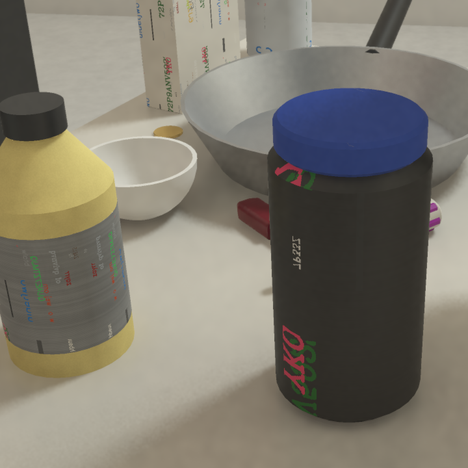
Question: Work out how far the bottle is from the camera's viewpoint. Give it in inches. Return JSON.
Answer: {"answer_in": 16.9}

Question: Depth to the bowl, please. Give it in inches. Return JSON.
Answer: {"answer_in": 25.5}

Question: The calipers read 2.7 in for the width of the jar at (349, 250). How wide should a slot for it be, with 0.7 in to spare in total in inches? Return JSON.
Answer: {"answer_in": 3.4}

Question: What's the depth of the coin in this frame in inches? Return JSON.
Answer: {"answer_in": 28.7}

